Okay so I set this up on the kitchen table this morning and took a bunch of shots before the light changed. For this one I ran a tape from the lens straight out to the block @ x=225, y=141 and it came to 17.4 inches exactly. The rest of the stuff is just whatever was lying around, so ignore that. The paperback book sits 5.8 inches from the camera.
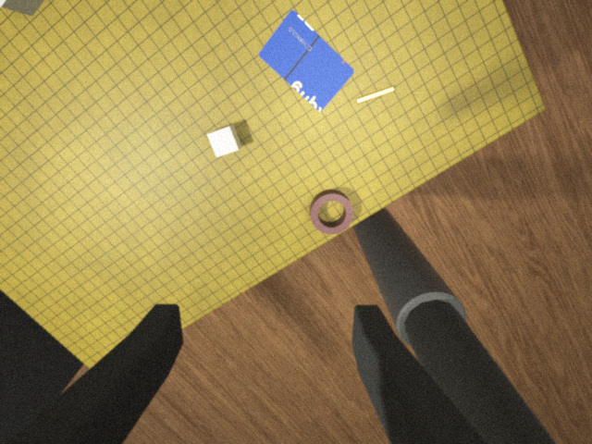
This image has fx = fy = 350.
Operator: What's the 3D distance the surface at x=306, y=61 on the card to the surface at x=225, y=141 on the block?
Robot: About 5.7 inches.
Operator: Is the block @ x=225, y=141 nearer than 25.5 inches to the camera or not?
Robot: Yes.
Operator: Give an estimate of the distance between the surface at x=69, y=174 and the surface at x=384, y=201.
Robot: About 17.7 inches.
